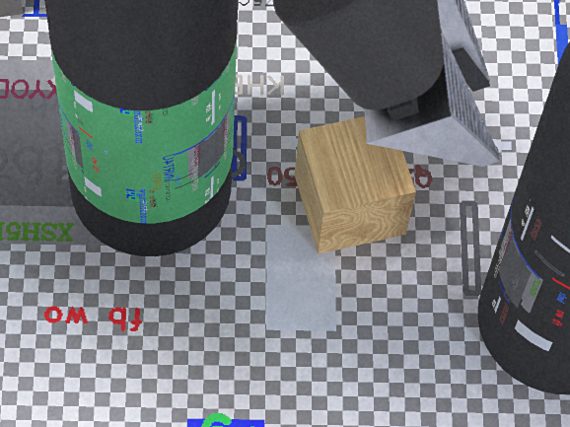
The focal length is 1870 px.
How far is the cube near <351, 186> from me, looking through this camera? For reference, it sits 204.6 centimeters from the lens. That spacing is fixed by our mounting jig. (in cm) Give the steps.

Depth = 204.6 cm (as stated)
So the depth is 204.6 cm.
